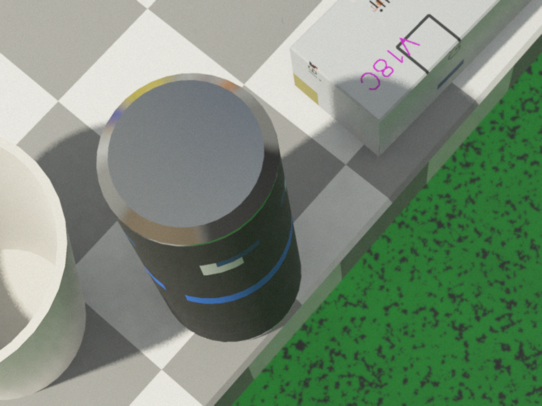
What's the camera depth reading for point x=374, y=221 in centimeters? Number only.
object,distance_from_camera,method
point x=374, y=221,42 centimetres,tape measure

42

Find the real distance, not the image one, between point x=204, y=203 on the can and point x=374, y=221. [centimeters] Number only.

12.1

